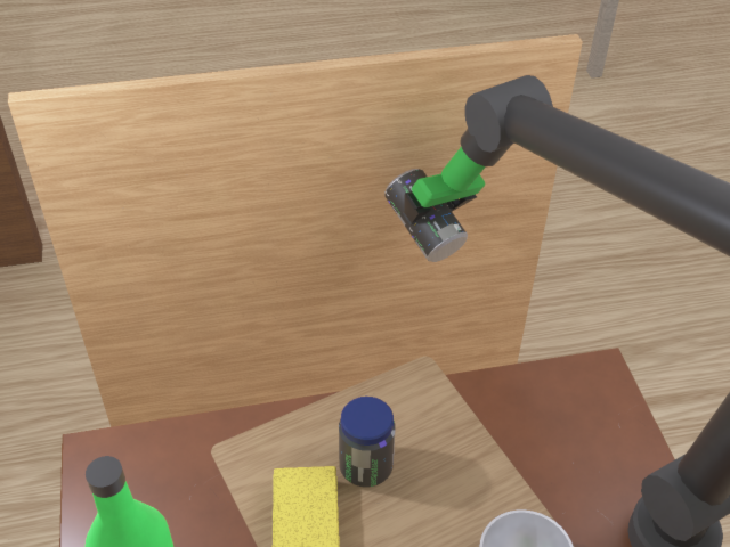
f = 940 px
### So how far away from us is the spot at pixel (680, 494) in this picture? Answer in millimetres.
Somewhere near 953 mm.

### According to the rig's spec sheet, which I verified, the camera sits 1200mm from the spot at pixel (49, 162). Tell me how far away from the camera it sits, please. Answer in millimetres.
The stated value is 1200 mm.

